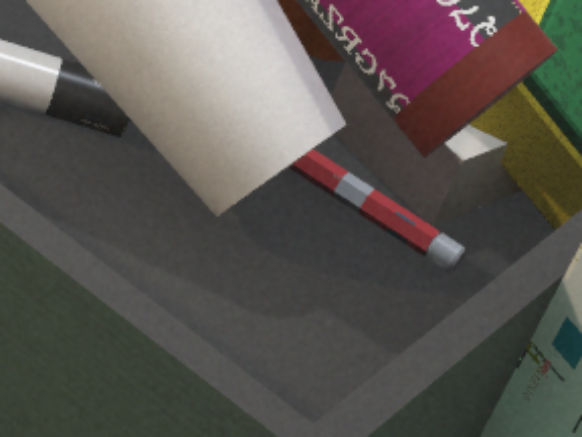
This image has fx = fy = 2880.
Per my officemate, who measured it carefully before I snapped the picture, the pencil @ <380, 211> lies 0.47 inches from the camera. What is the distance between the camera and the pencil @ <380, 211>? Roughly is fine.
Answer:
It looks closer to 36 inches, so I'd double-check that 0.47 inches.
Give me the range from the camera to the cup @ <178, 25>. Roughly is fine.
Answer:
about 33 inches
